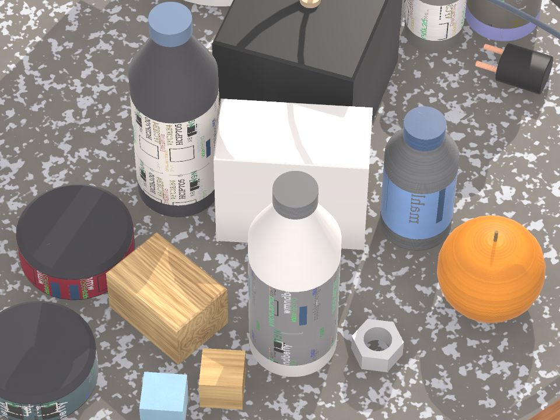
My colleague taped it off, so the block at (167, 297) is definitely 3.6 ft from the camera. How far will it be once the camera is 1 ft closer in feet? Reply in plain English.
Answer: That comes to 2.6 ft.
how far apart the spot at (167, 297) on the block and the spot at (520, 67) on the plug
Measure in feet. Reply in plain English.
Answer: It comes to 0.8 ft.
